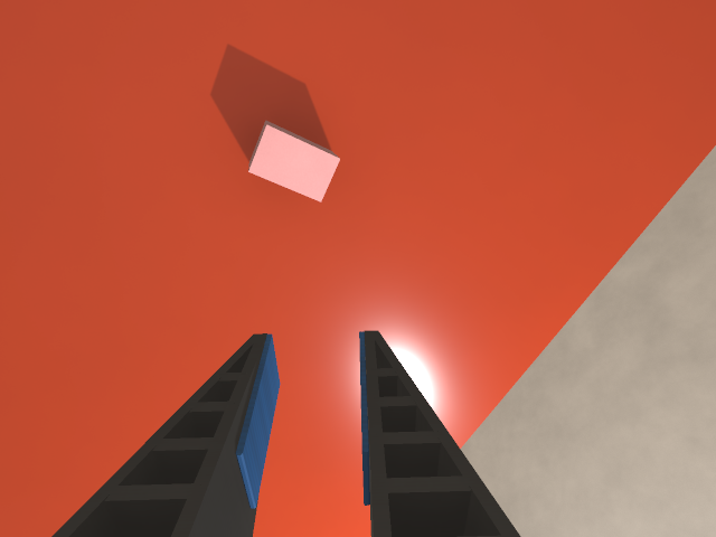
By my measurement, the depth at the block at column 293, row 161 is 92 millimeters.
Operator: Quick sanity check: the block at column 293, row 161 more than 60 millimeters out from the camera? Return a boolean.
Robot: True
